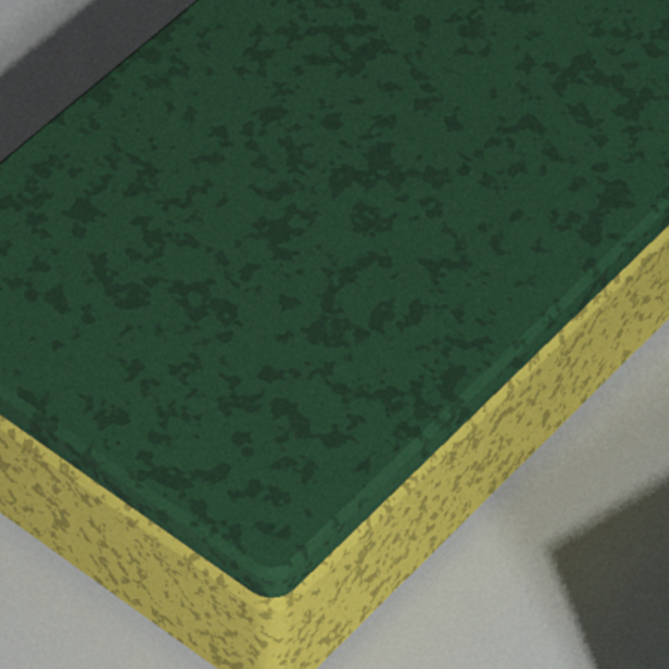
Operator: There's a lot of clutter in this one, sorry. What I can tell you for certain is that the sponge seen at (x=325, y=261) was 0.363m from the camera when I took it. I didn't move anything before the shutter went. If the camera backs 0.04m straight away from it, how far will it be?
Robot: It works out to 0.403m.
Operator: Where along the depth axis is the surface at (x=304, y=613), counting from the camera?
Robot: The depth is 0.346m.
